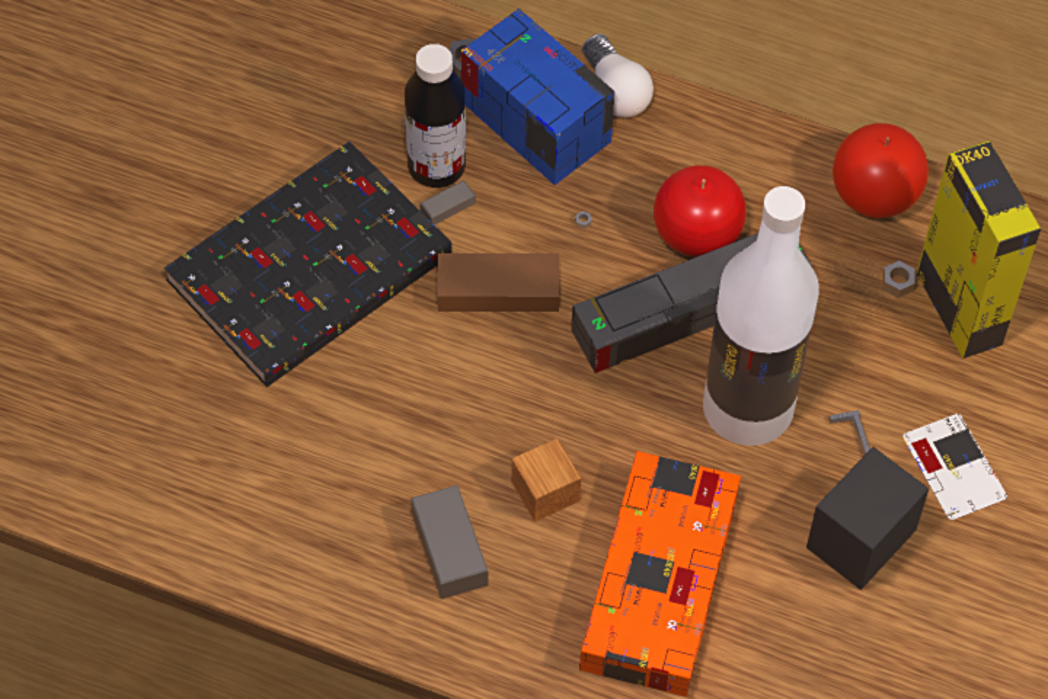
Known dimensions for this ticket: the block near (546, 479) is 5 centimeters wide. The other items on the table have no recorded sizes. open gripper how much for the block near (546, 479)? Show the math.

Physical span = 5.0 cm (given)
So the width is 5.0 cm.
